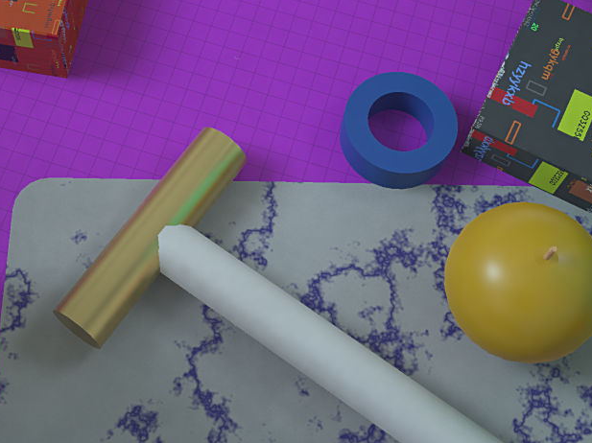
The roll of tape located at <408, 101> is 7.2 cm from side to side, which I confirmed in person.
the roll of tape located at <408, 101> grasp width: 7.2 cm.
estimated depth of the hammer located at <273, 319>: 61.8 cm.
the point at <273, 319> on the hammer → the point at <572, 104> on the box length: 23.9 cm.
